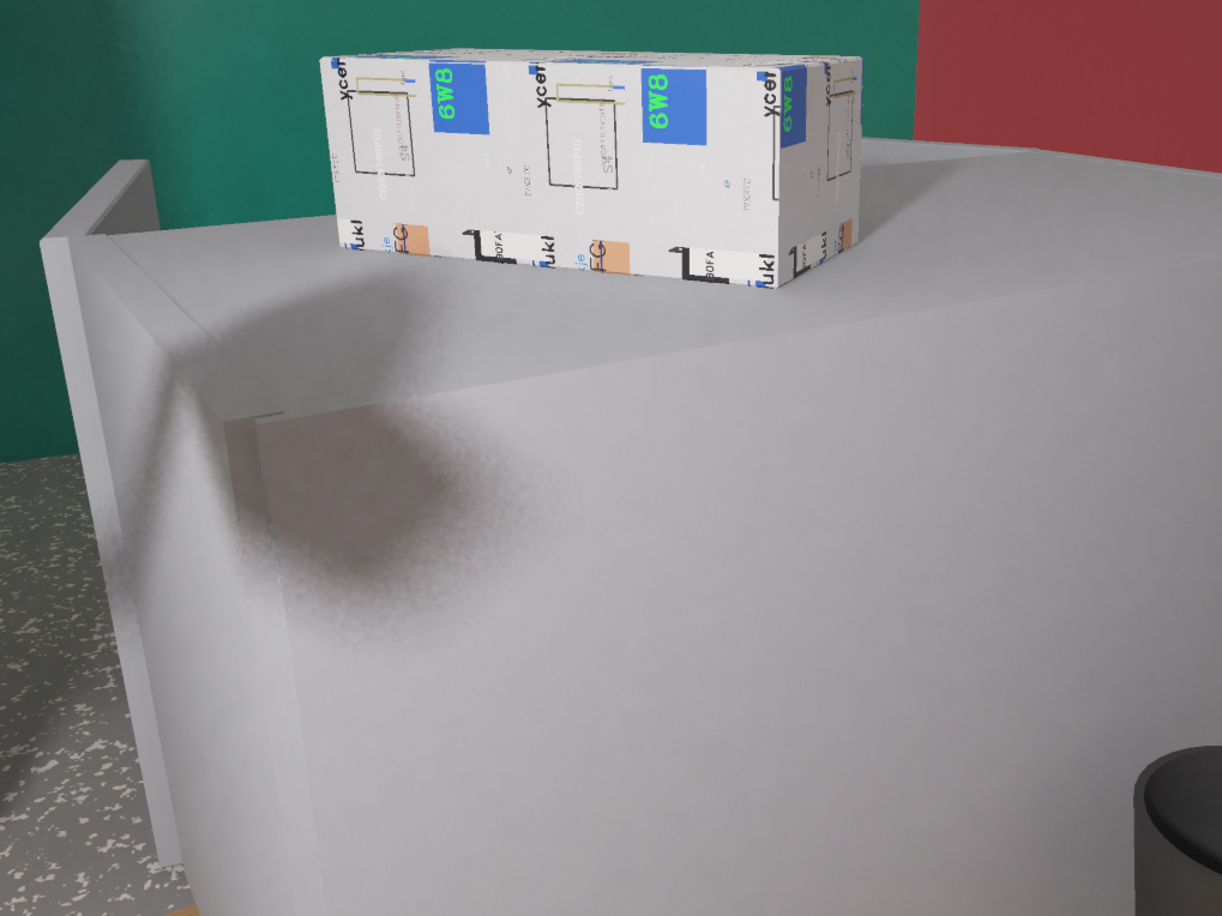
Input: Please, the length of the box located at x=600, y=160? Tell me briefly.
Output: 16 cm or so.
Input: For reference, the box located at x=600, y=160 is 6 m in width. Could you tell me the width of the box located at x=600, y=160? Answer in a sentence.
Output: That 6 m doesn't fit this picture. I'd estimate 6 cm.
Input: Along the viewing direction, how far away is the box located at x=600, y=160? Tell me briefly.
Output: Approximately 34.3 cm.
